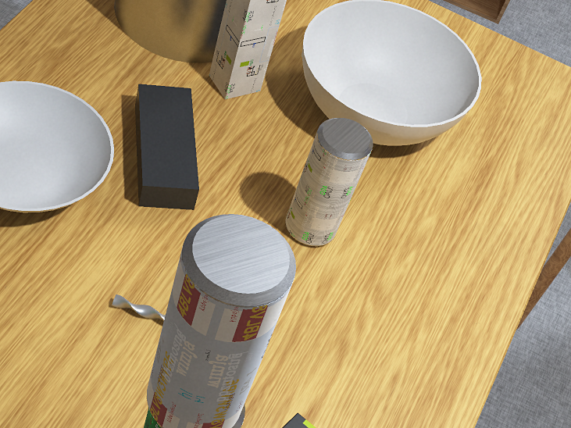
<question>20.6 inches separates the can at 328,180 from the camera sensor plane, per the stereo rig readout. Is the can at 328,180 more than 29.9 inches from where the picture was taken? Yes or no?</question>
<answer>No.</answer>
